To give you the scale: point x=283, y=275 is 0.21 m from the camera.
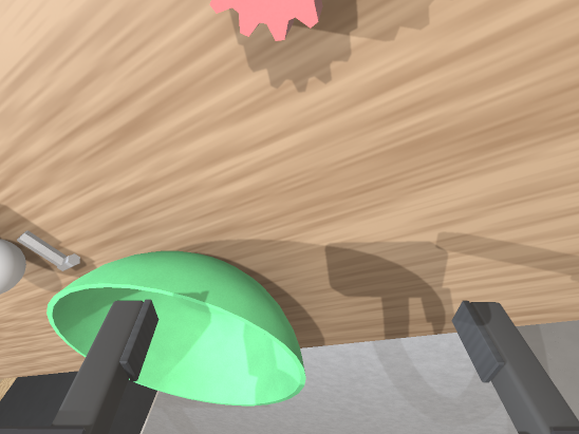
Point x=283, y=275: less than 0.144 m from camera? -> no
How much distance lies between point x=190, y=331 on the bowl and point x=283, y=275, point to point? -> 0.106 m
